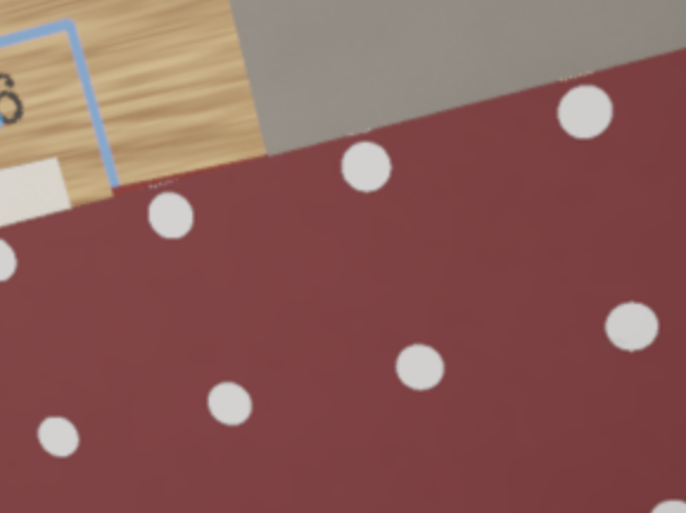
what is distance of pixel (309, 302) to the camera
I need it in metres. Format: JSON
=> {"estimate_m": 0.209}
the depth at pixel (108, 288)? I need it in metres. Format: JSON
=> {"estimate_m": 0.217}
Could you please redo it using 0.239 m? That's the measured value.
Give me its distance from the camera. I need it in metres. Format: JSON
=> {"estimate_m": 0.239}
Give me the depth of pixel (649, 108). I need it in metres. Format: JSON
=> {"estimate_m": 0.206}
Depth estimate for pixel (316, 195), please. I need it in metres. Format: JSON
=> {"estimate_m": 0.224}
